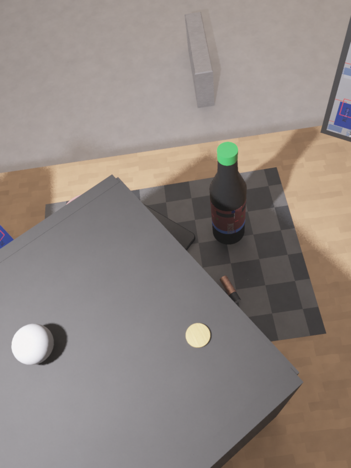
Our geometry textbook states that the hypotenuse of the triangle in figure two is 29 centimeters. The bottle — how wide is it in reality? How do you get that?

Depth ≈ 66.7 cm
Opposite edges: (210, 193), (246, 193)
Span in pixels = 246 − 210 = 36 px
Focal length ≈ 420 px
Physical span = depth × span in pixels / focal length = 66.7 × 36 / 420 = 5.7 cm
